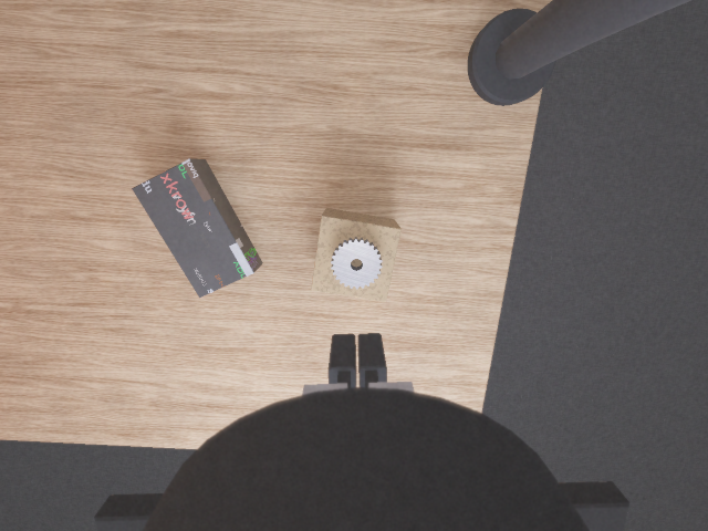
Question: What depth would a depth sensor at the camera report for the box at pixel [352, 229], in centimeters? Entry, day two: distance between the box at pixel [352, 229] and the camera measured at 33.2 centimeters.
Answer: 33.2

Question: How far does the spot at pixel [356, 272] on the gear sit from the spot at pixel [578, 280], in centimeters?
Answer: 111.4

